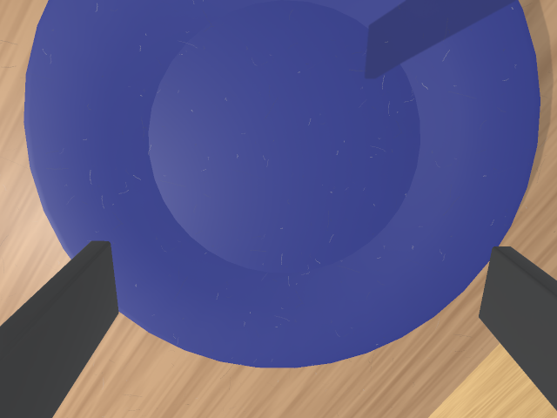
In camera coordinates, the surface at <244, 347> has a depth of 250 millimeters.
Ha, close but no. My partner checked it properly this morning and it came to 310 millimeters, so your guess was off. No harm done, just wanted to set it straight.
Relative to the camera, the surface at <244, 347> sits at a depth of 310 millimeters.
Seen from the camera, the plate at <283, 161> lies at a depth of 287 millimeters.
